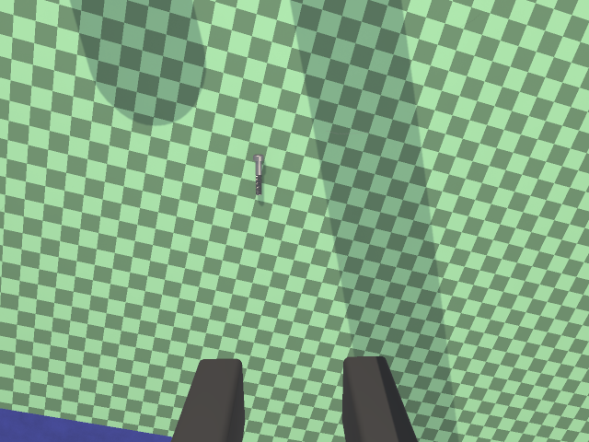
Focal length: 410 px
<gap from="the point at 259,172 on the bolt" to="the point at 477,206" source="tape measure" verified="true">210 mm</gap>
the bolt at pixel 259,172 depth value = 362 mm
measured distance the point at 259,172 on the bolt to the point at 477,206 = 210 mm
